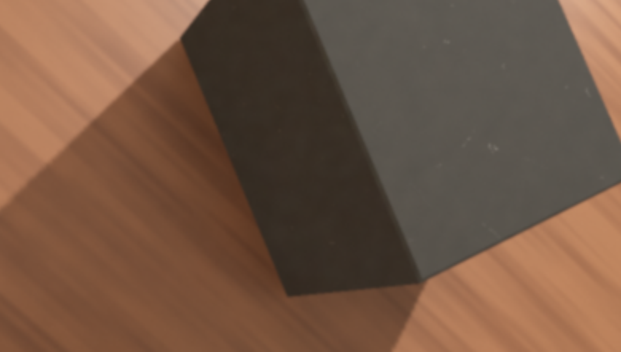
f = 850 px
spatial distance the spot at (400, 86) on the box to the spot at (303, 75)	2 centimeters
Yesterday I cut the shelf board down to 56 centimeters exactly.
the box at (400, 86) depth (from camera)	20 centimeters
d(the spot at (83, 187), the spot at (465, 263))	13 centimeters
